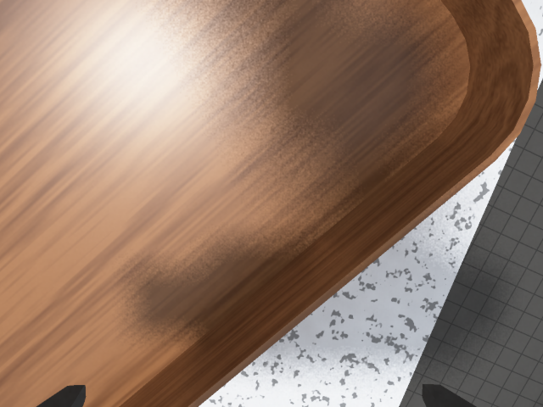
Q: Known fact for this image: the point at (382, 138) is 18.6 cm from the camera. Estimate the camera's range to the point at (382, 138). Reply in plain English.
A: The depth is 18.6 cm.
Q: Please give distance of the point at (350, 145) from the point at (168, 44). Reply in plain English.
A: It comes to 6 cm.
